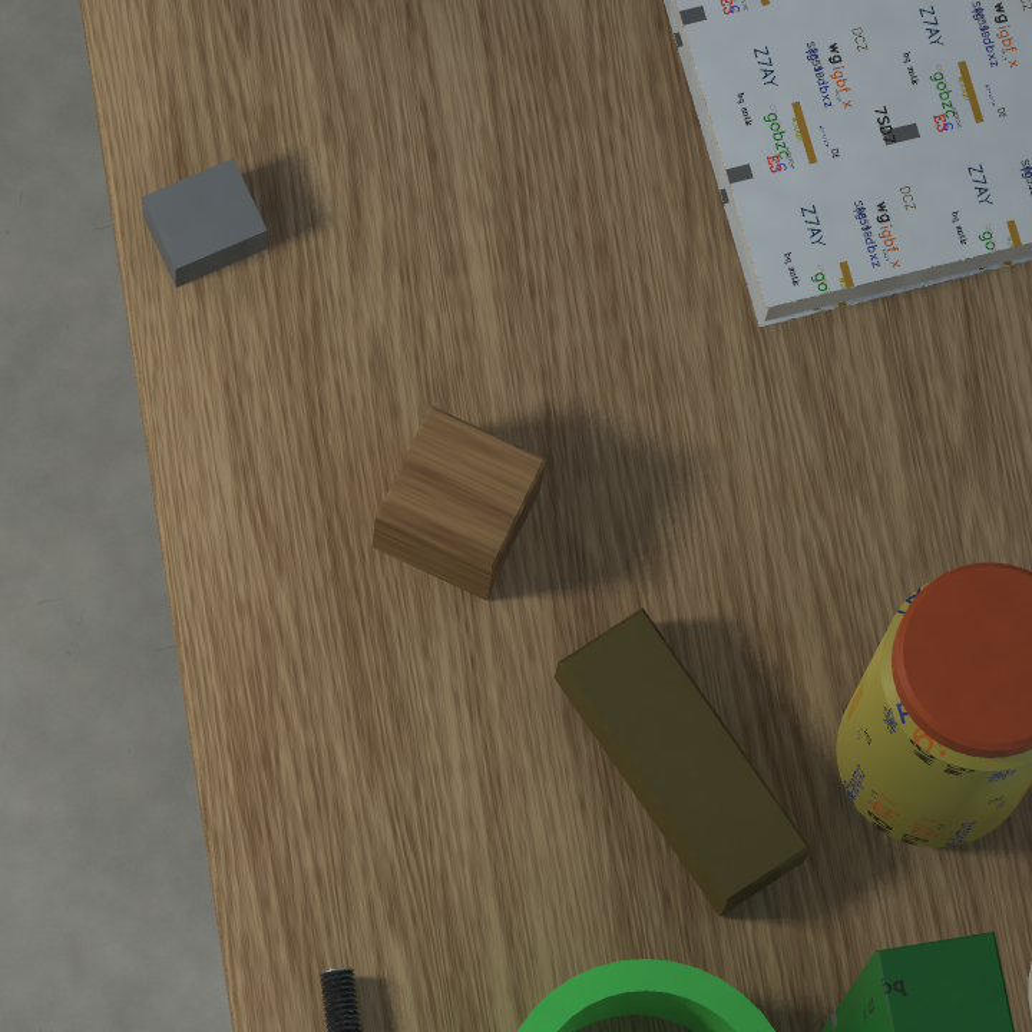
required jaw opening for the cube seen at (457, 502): 0.04 m
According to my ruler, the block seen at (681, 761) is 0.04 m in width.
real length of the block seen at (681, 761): 0.11 m
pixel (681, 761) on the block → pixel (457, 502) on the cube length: 0.12 m
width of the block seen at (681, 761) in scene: 0.04 m
